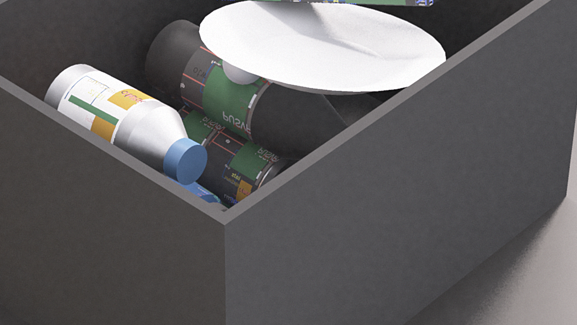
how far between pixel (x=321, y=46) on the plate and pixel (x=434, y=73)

0.15m

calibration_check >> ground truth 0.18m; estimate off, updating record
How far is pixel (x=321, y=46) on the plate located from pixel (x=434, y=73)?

0.18m

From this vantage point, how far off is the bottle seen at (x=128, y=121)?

1.7m

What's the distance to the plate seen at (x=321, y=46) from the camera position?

1.89m

